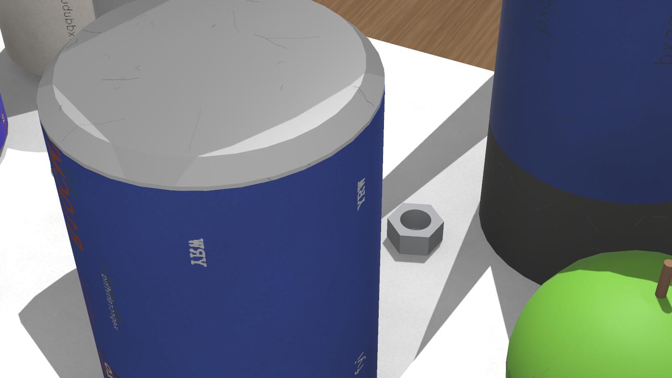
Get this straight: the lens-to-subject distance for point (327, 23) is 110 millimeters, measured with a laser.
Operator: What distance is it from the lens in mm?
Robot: 110 millimeters from the camera.
